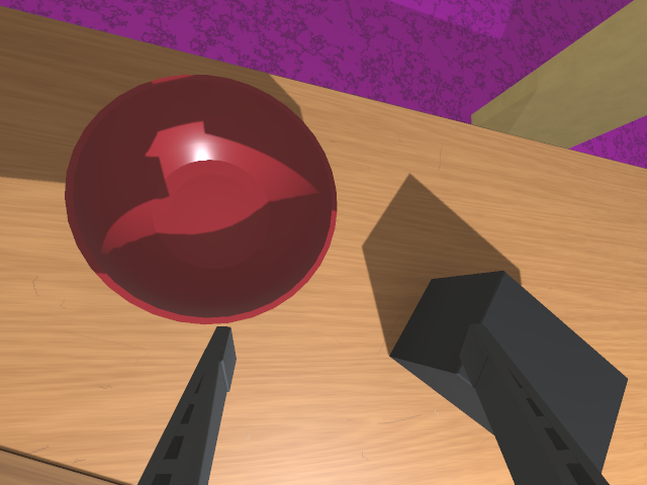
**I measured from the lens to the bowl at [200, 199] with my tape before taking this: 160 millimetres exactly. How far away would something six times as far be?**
That would be 960 millimetres.

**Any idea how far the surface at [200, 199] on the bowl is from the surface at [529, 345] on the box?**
156 millimetres

